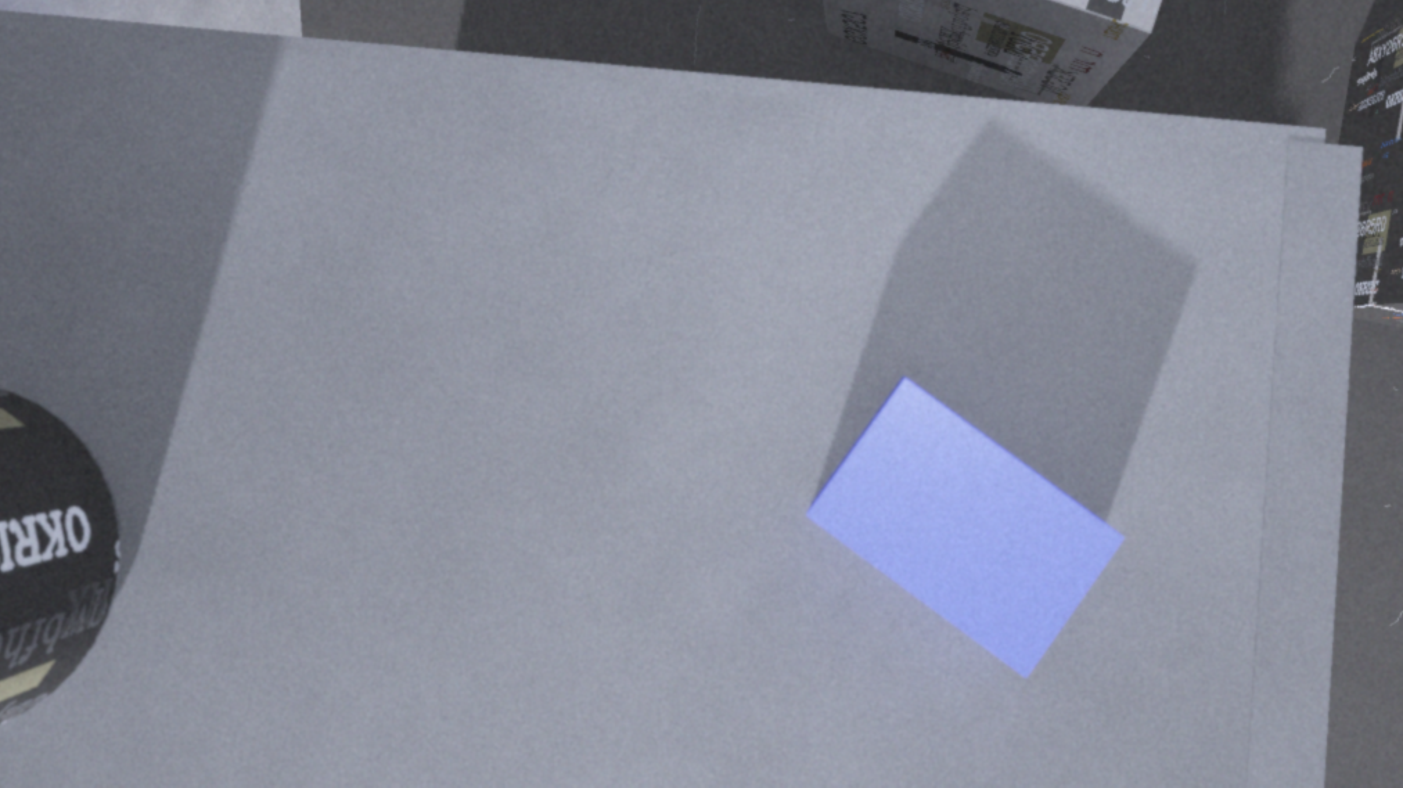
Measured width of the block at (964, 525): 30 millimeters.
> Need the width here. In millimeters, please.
30 millimeters
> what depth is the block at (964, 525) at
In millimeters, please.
228 millimeters from the camera.
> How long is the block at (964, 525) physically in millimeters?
It's 48 millimeters long.
